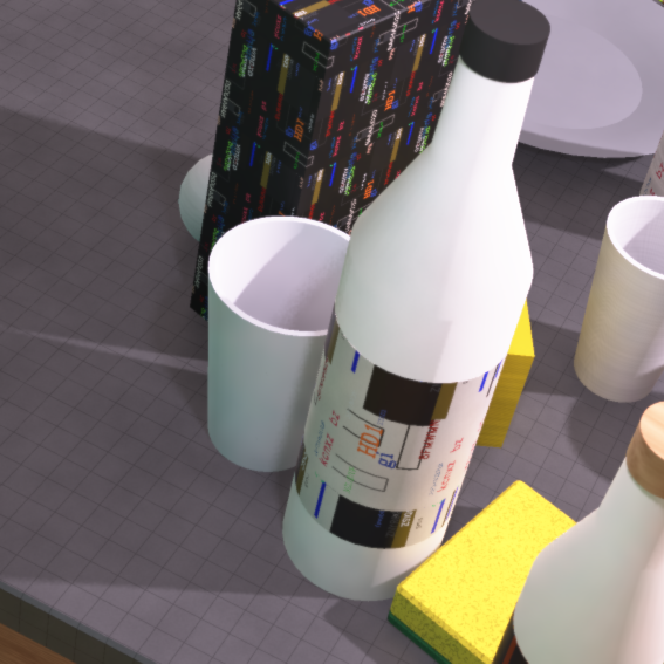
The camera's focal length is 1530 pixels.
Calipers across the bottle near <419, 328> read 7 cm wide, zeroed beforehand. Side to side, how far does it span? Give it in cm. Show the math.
Actual size ≈ 7.0 cm, as given
Answer: 7.0 cm
